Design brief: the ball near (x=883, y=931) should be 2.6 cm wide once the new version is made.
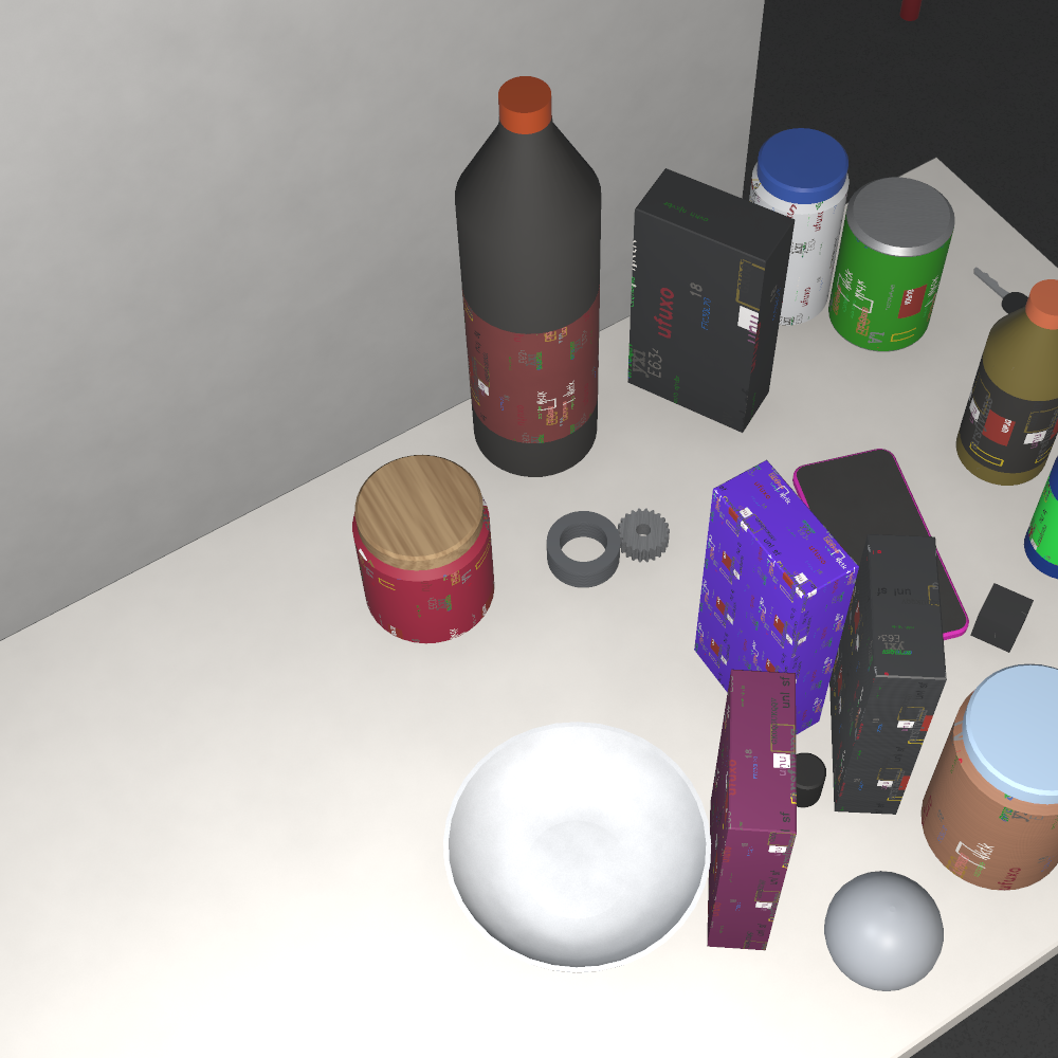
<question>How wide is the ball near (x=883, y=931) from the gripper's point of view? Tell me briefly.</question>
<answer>I'd put it at 6.5 cm.</answer>
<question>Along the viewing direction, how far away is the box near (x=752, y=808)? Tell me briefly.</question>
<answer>Roughly 87.7 cm from the viewpoint.</answer>
